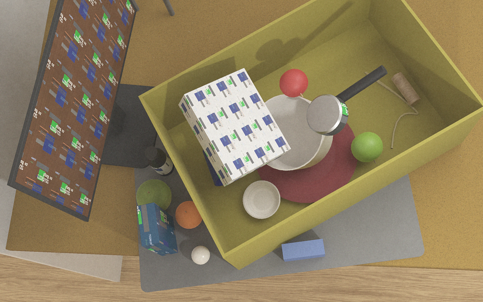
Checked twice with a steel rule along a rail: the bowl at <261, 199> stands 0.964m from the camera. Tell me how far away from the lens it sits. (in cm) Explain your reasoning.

Depth ≈ 96.4 cm, as given
There's nothing to calculate: the depth is 96.4 cm.
